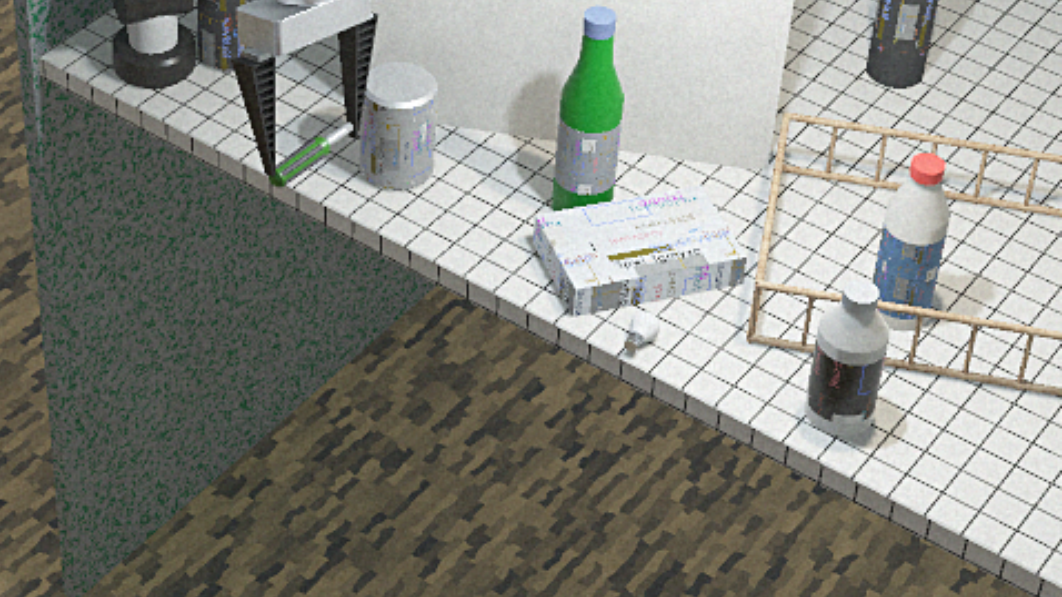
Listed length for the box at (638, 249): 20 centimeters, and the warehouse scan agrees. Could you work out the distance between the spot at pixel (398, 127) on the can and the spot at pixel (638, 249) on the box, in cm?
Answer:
29 centimeters
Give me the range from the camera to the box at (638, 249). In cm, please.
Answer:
253 centimeters
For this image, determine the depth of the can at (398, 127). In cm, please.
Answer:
261 centimeters
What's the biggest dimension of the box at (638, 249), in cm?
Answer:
20 centimeters
